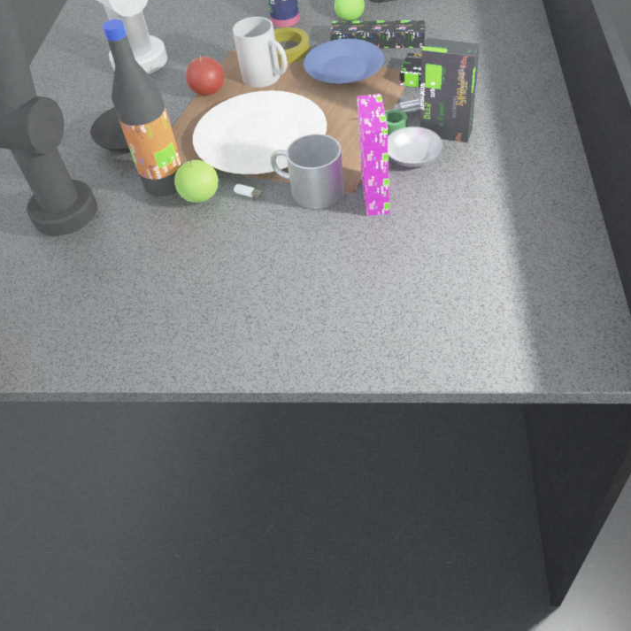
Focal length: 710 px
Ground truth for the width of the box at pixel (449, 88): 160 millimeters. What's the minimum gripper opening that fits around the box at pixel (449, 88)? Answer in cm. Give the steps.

True size = 16.0 cm (from the question)
So the width is 16.0 cm.
